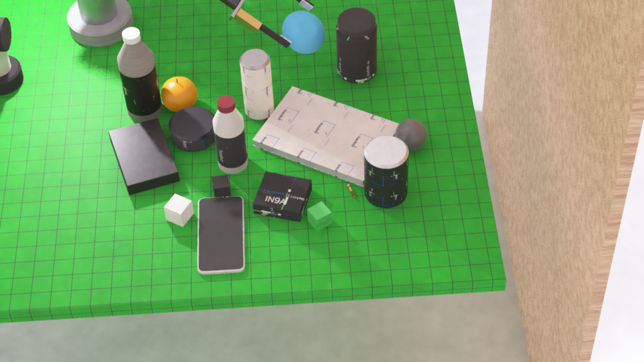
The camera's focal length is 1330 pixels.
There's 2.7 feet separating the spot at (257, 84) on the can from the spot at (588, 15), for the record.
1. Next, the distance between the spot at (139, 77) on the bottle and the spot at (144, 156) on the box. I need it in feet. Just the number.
0.6
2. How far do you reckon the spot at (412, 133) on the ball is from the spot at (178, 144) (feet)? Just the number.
1.9
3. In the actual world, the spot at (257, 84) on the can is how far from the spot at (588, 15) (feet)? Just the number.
2.7
